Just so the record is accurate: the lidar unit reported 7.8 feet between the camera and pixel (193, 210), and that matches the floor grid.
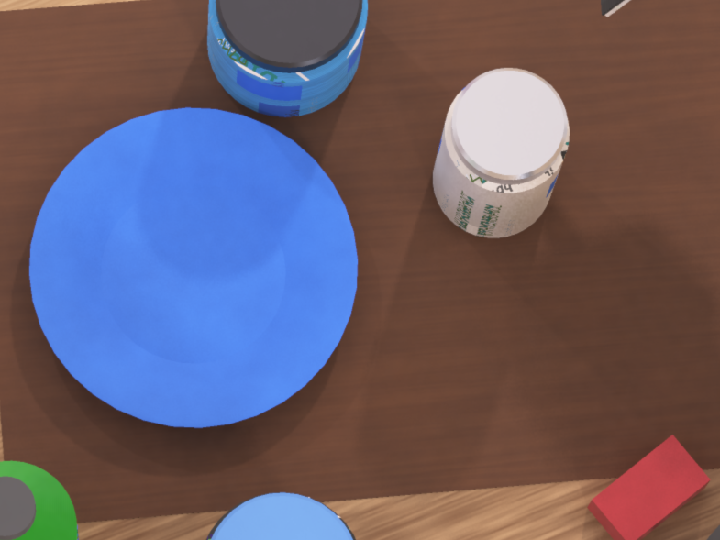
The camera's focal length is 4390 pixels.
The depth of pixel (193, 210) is 7.8 feet.
